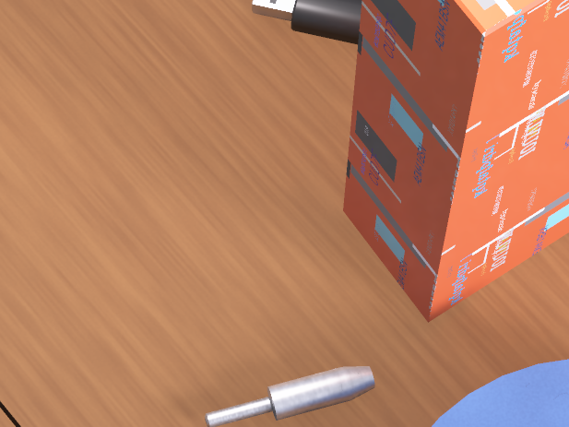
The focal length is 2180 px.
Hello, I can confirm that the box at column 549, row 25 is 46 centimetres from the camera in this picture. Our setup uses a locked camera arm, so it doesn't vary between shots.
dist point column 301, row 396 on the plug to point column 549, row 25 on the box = 15 centimetres
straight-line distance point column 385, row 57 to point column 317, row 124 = 11 centimetres
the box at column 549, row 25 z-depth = 46 centimetres
